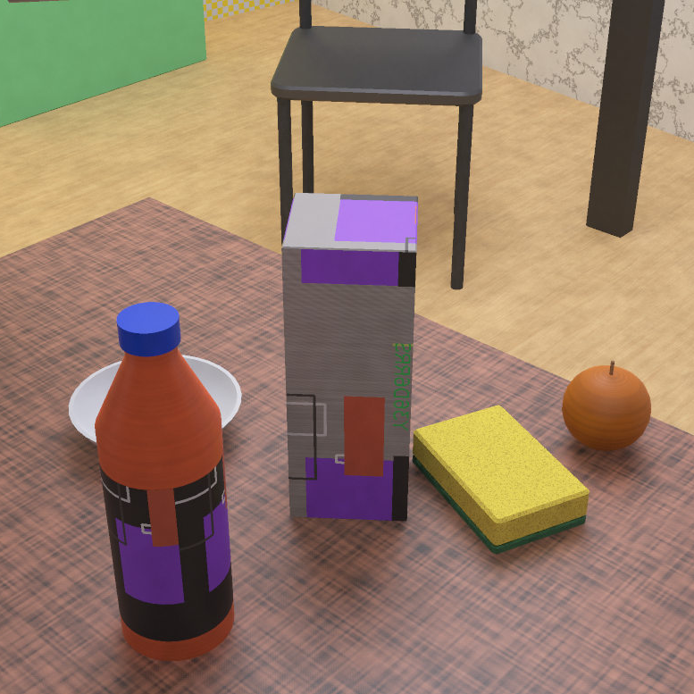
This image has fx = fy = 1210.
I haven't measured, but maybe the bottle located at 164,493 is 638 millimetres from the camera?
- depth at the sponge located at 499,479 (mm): 758
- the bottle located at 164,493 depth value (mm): 603
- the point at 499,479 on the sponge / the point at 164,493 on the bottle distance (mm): 243
